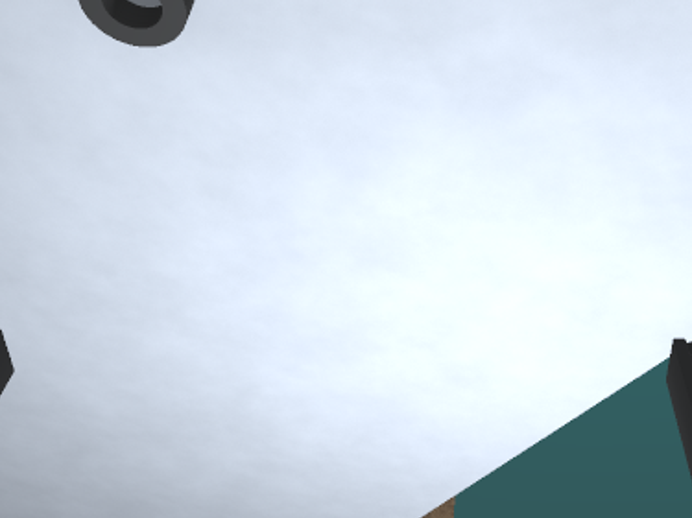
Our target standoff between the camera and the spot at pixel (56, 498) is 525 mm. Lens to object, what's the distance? 1106 mm.
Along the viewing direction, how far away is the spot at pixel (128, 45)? 563 mm.
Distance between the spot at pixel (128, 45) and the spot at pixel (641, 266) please 367 mm.
